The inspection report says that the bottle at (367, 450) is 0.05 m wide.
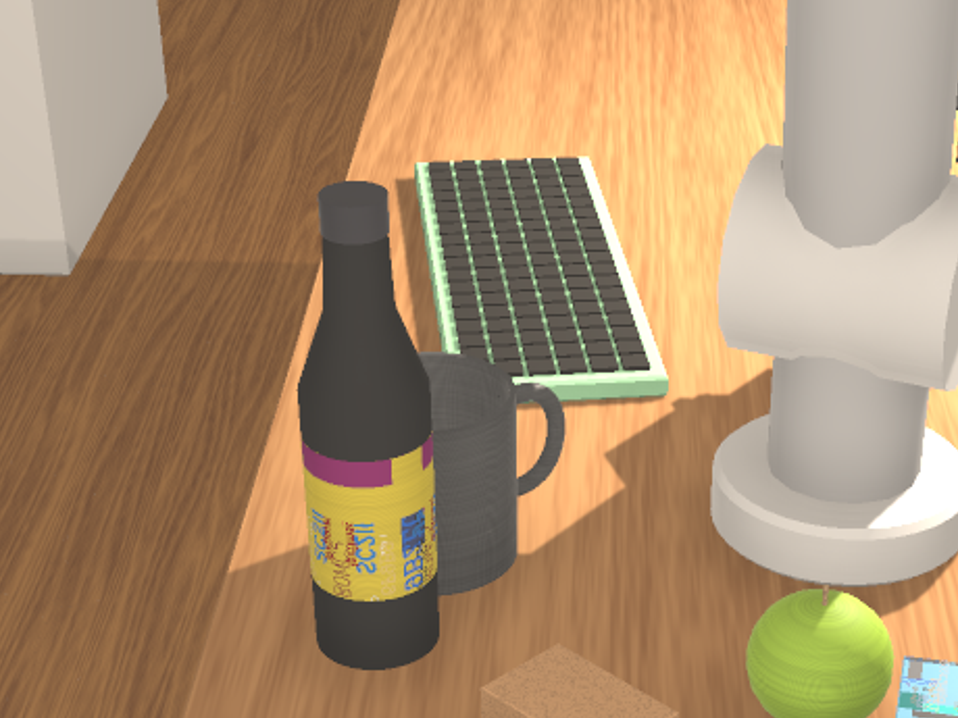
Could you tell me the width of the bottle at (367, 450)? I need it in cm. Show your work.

Real size = 5.0 cm (from the question)
No estimate is needed, so the answer is 5.0 cm.
